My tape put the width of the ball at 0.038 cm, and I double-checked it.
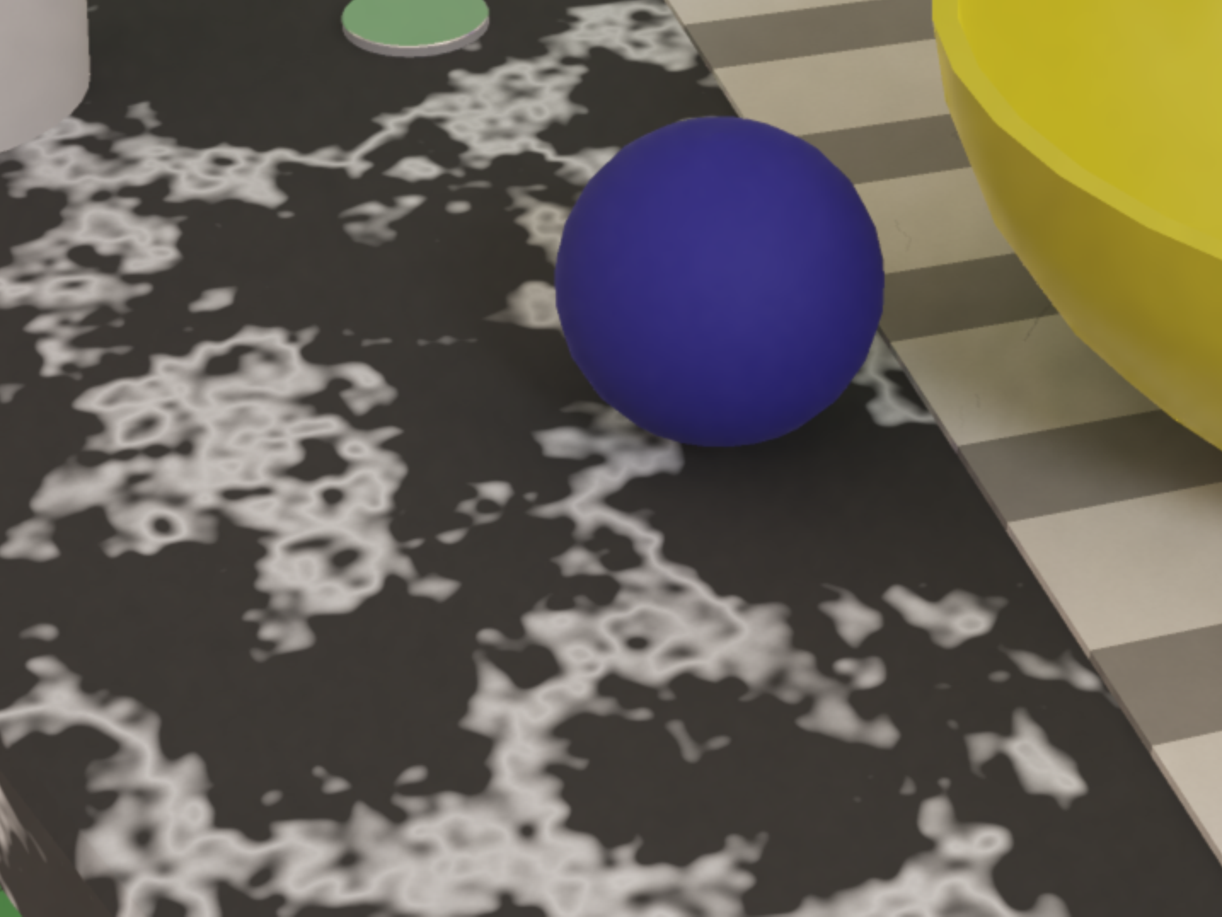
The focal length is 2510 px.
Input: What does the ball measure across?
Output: I think there's been a mix-up: it looks like 0.038 metres, not 0.038 cm.
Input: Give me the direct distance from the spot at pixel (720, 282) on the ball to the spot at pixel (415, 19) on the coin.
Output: I get 0.136 metres.
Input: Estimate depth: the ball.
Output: It's roughly 0.284 metres from the lens.
